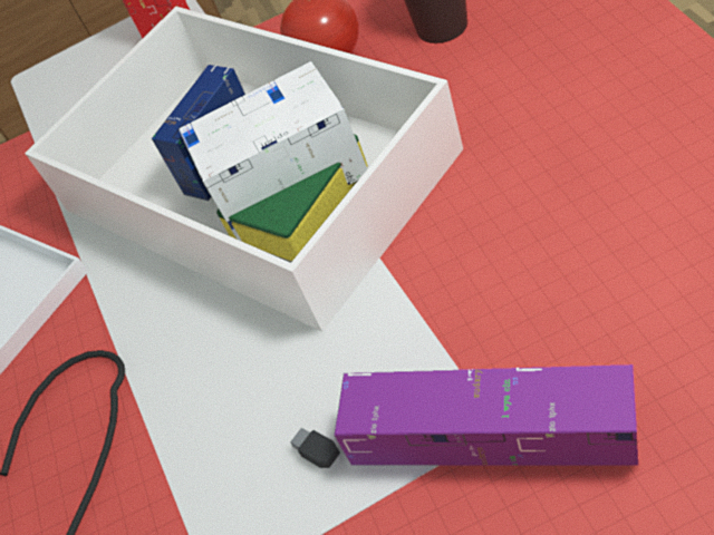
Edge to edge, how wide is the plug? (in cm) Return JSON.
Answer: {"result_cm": 1.9}
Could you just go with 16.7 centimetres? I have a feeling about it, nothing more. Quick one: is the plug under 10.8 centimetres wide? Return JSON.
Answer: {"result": true}
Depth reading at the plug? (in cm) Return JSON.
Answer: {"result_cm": 63.8}
